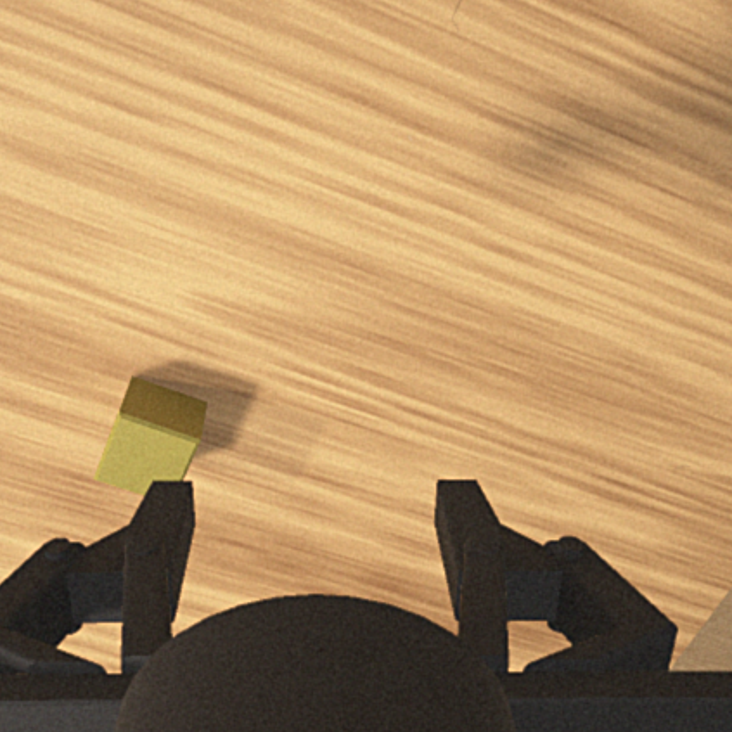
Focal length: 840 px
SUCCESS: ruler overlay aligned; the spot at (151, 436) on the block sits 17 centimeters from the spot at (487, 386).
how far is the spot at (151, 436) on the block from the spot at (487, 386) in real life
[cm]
17 centimeters.
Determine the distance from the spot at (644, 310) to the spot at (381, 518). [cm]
Approximately 17.6 centimeters.
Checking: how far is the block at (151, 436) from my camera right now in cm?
Approximately 38.5 centimeters.
